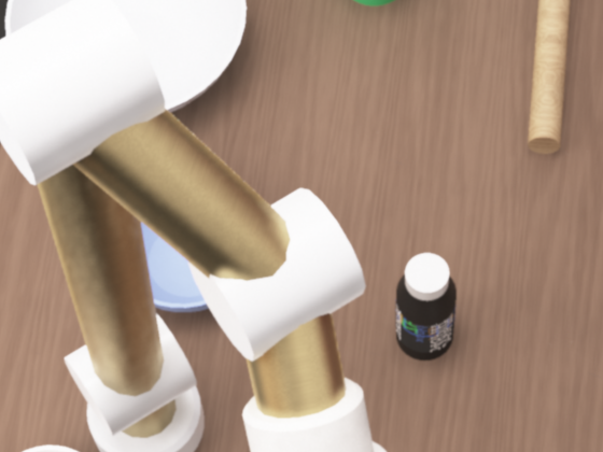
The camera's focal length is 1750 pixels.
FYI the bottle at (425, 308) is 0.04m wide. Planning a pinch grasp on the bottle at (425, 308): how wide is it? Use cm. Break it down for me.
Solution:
Physical span ≈ 4.0 cm, as given
There's nothing to calculate: the width is 4.0 cm.
